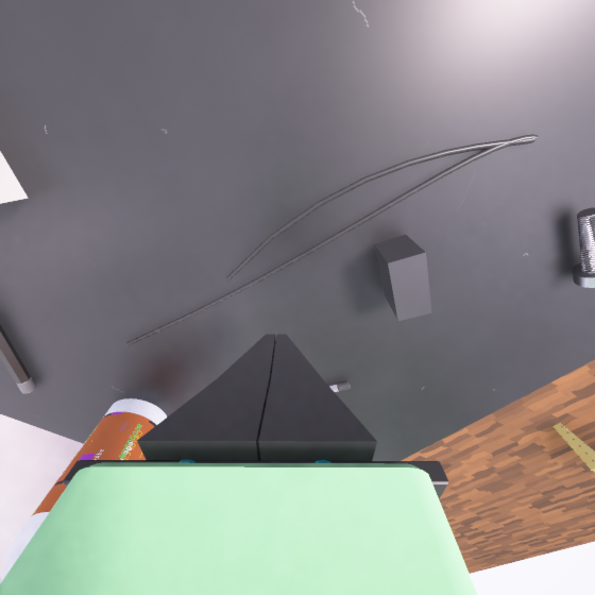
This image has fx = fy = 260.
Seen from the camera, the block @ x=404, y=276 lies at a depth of 0.15 meters.
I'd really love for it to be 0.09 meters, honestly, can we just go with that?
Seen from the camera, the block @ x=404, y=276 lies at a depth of 0.15 meters.
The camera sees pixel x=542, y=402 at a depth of 1.58 meters.
